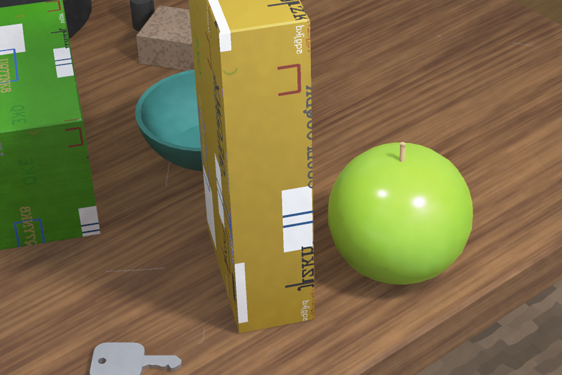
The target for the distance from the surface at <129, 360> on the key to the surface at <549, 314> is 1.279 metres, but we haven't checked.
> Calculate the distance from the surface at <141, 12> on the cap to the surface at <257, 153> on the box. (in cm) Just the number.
30.7
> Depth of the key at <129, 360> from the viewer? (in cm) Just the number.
61.1
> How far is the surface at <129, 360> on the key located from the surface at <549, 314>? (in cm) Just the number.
110.4
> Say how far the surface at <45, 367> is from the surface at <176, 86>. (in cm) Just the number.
20.9
